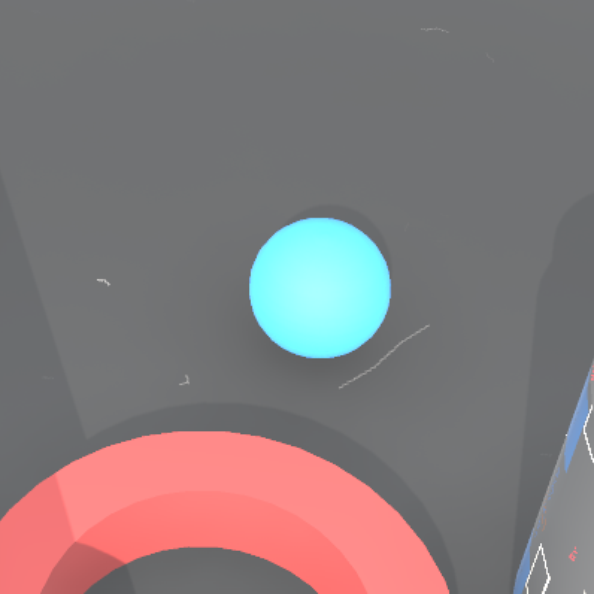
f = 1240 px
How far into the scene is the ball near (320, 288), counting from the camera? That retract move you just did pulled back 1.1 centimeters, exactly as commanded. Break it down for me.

Real size: about 3.9 cm
Endpoints: (249, 288), (390, 288)
Apparent size = 390 - 249 = 141 px
Depth = focal length * real size / apparent size = 1240 * 3.9 / 141 = 34.3 cm
